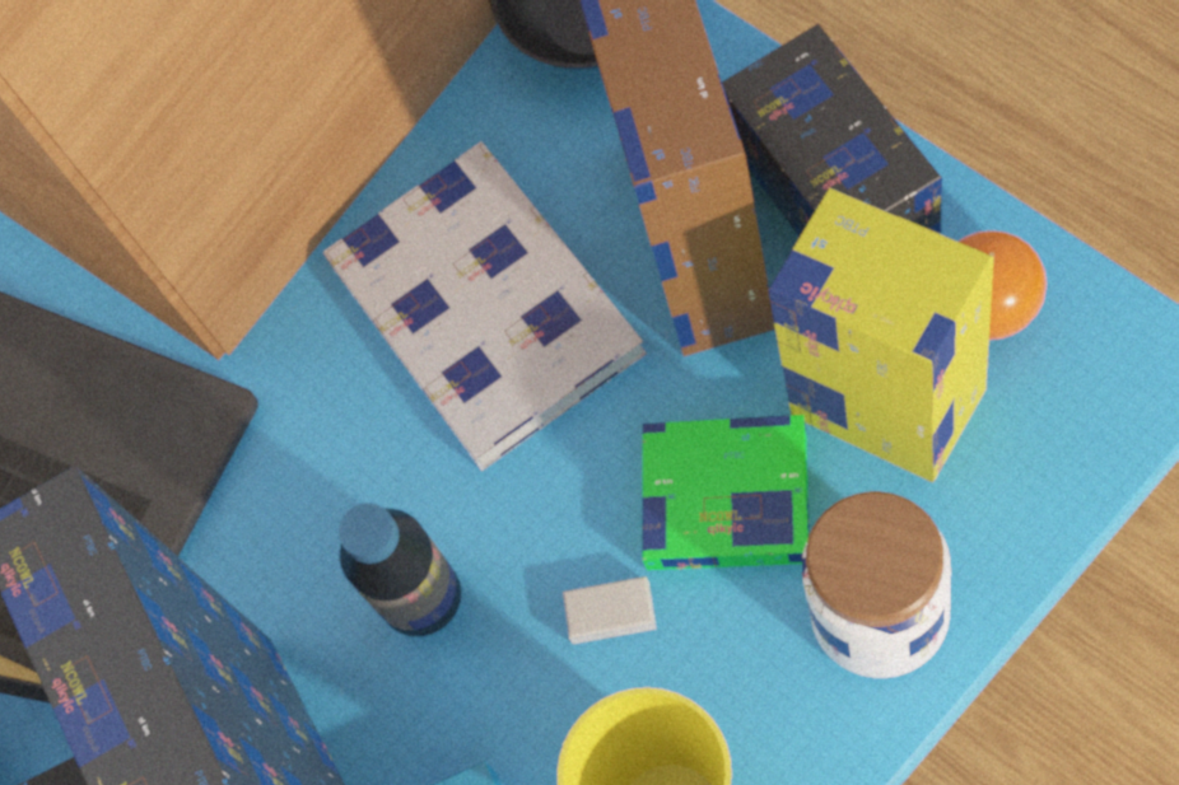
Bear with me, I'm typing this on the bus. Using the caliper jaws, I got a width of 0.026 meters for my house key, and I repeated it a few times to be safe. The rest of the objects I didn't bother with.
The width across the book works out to 0.123 meters.
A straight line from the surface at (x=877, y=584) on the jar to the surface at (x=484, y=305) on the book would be 0.328 meters long.
